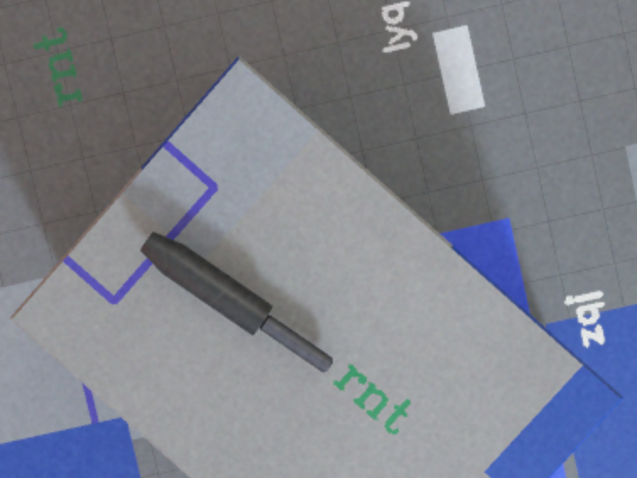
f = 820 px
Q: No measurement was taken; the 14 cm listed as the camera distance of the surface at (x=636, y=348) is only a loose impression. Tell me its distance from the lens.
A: 24.4 cm.
